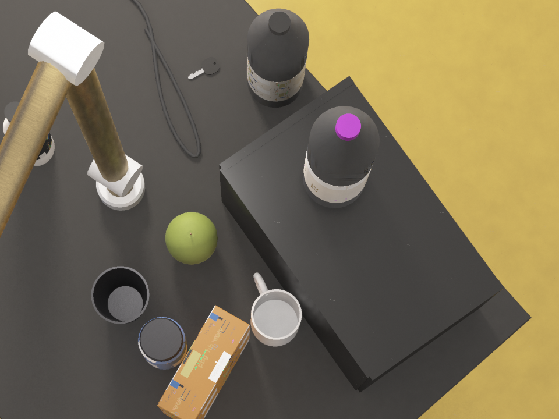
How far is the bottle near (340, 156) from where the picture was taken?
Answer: 2.01 meters
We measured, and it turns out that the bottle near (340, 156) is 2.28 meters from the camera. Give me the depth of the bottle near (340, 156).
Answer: 2.28 meters
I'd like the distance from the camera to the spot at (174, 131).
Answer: 2.86 meters
